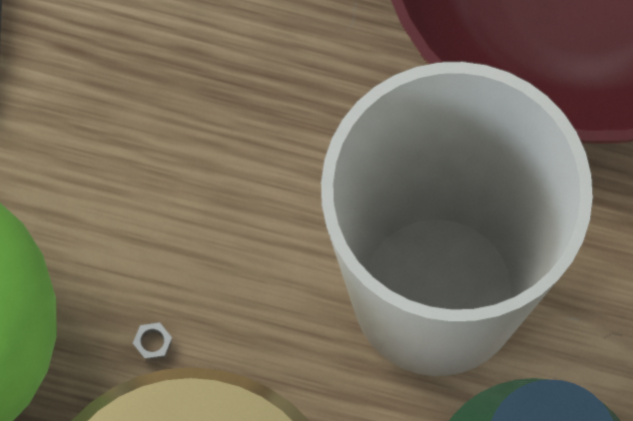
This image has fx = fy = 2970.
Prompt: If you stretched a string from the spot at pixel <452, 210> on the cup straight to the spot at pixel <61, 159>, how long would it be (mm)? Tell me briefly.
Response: Roughly 114mm.

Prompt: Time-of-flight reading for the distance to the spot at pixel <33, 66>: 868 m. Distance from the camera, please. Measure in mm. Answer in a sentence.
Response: That 868 m doesn't fit this picture. I'd estimate 868mm.

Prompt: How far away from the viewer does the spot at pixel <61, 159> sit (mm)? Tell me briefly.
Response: 860mm or so.

